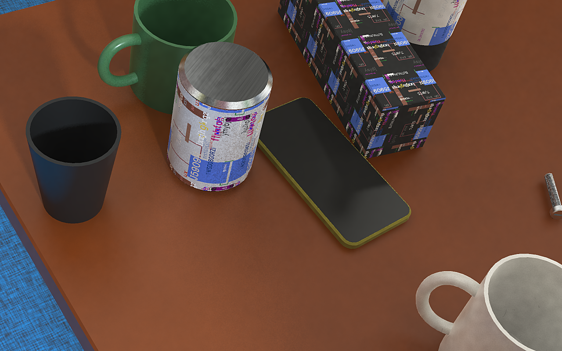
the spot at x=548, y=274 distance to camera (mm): 640
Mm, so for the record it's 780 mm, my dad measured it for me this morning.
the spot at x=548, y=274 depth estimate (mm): 780
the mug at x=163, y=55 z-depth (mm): 896
